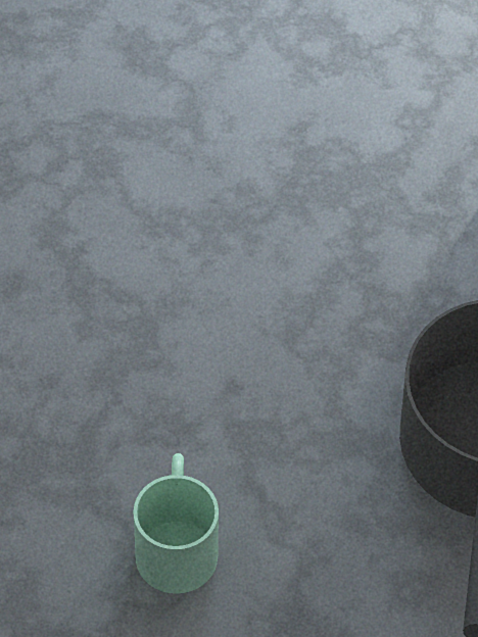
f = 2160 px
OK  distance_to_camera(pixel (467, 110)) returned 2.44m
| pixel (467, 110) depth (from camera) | 2.44m. |
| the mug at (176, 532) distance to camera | 2.12m. |
